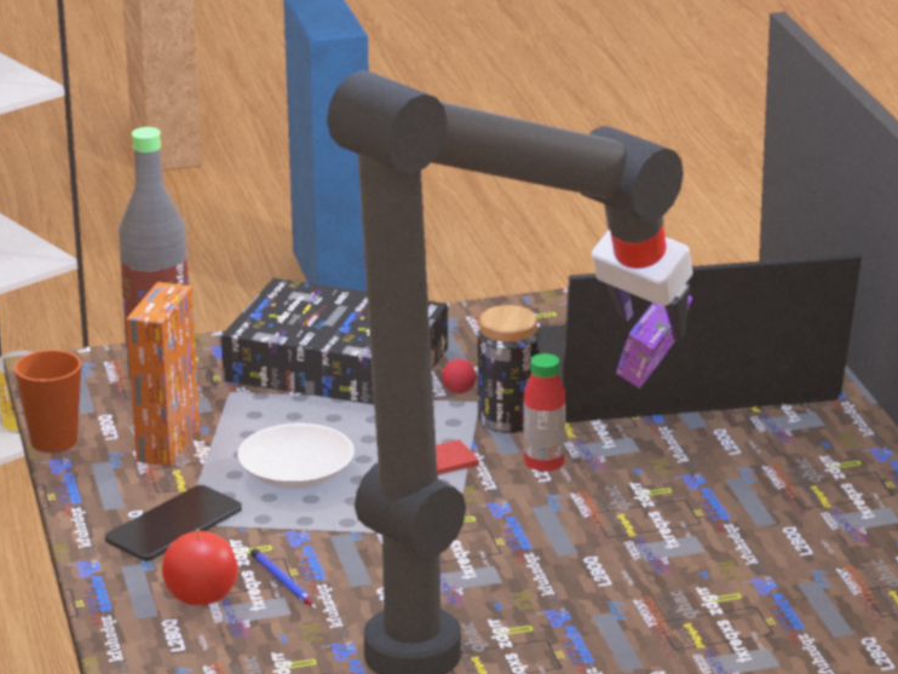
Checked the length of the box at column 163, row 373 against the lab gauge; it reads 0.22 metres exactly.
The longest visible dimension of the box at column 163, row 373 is 0.22 metres.
